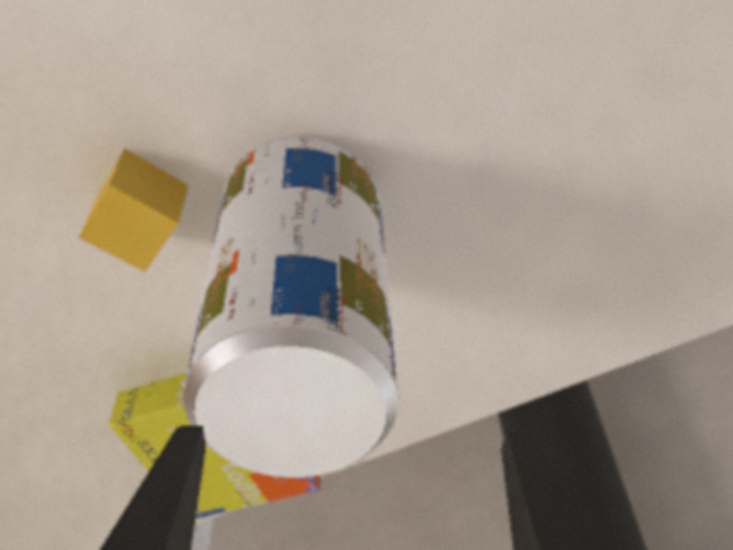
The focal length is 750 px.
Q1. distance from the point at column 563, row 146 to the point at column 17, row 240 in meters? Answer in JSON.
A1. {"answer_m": 0.234}

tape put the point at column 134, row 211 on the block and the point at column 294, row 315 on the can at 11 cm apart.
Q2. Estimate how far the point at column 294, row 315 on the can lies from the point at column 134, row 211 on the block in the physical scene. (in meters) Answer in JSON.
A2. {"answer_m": 0.11}

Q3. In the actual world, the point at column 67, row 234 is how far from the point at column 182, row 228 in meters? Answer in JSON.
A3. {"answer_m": 0.051}

